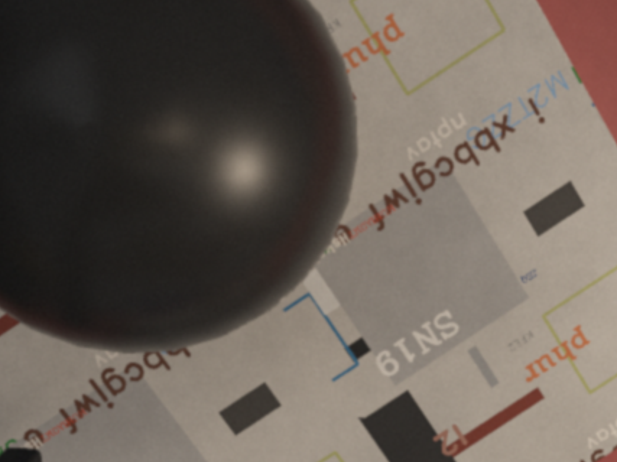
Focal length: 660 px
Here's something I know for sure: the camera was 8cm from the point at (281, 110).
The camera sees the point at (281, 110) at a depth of 8cm.
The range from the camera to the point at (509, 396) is 15cm.
